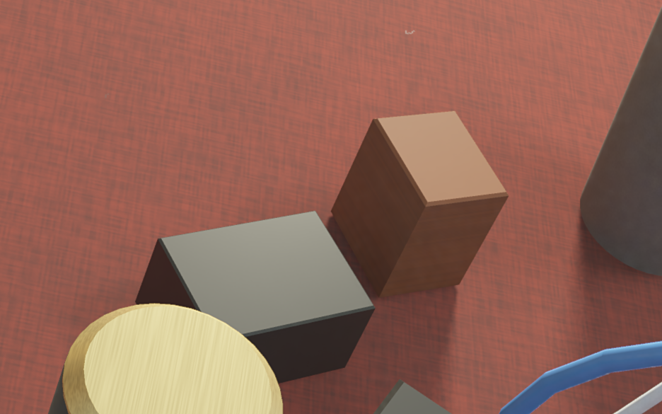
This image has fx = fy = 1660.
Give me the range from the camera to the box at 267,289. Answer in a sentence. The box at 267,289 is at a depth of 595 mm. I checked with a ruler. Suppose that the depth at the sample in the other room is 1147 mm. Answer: It's 595 mm away.
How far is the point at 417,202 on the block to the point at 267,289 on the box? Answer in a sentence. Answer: It comes to 72 mm.
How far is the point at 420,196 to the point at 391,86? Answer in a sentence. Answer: I get 140 mm.
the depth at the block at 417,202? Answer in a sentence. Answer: It's 629 mm away.
